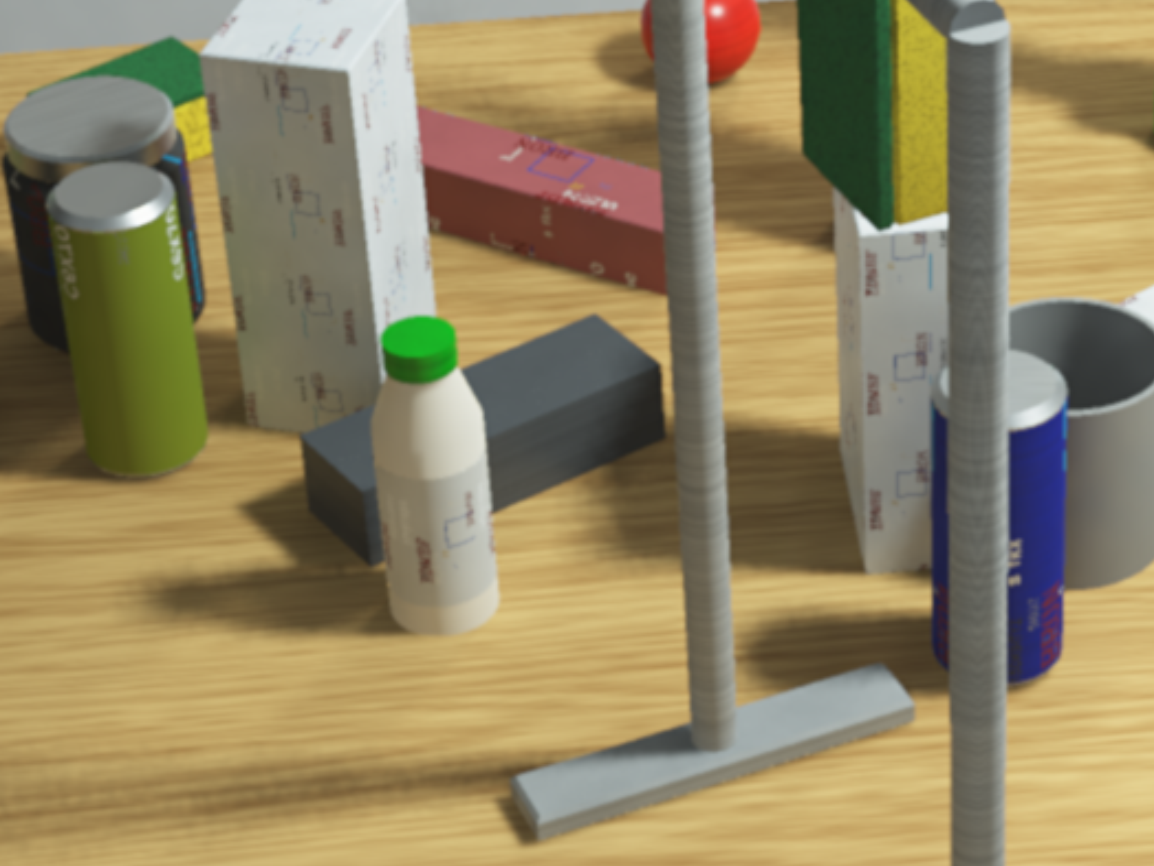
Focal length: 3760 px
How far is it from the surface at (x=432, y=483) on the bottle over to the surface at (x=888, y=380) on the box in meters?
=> 0.19 metres
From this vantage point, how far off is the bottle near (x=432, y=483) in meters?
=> 1.5 metres
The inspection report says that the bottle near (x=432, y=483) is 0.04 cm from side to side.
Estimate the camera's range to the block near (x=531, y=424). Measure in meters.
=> 1.6 metres
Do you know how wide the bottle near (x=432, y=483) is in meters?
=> It looks closer to 0.04 metres, so I'd double-check that 0.04 cm.
